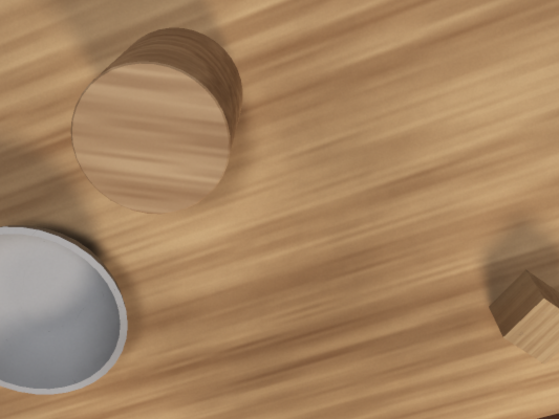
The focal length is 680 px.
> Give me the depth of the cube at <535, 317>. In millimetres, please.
274 mm
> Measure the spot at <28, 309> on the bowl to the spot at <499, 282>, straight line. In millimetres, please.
206 mm
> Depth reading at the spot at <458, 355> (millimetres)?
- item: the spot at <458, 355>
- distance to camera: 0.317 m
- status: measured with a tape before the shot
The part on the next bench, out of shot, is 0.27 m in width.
317 mm
